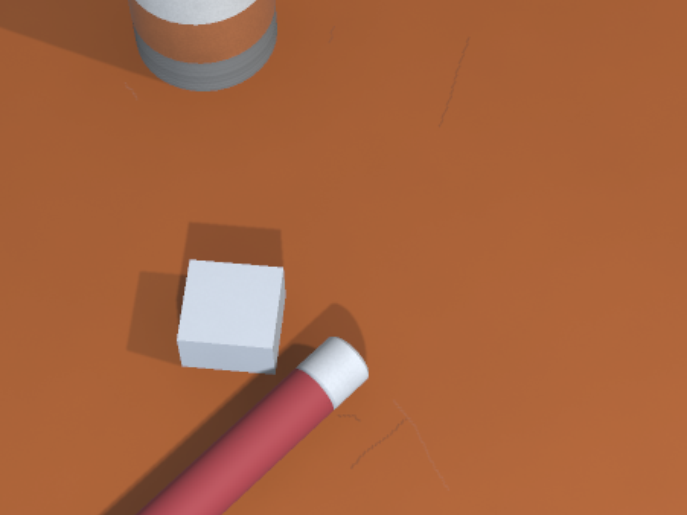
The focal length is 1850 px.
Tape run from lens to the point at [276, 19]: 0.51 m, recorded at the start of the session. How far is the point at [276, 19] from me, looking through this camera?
0.51 m.
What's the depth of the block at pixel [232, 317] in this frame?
0.455 m.
